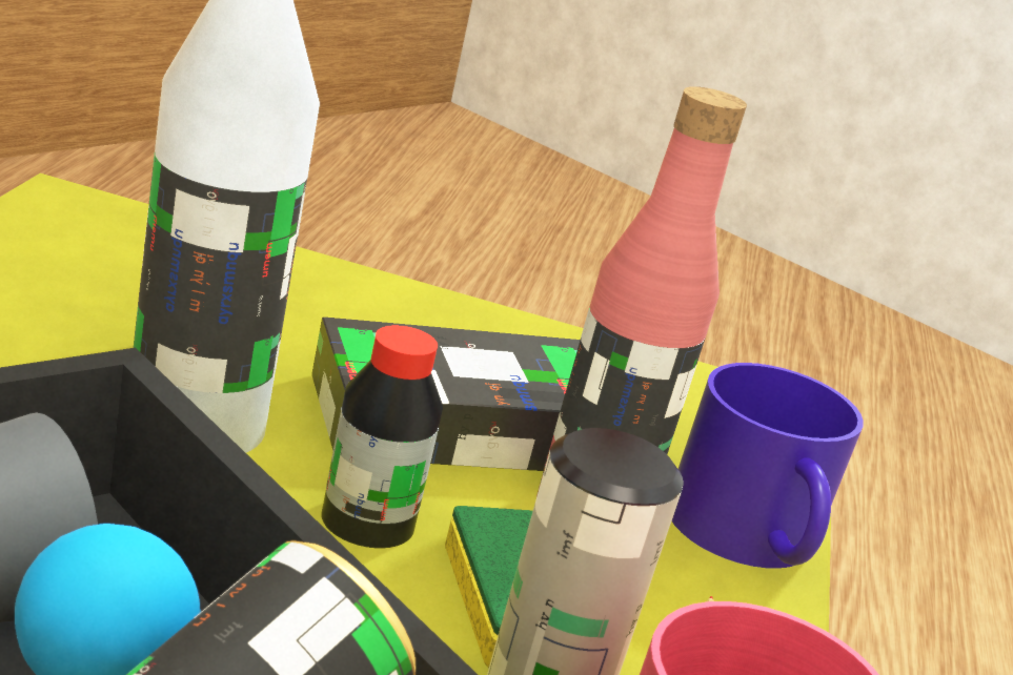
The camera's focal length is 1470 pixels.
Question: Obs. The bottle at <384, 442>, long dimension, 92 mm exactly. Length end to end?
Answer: 92 mm.

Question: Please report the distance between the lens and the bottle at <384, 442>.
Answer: 581 mm.

